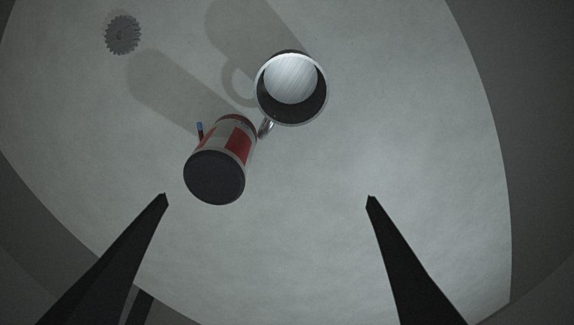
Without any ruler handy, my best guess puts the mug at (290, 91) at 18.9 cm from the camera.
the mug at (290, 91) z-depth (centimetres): 31.9
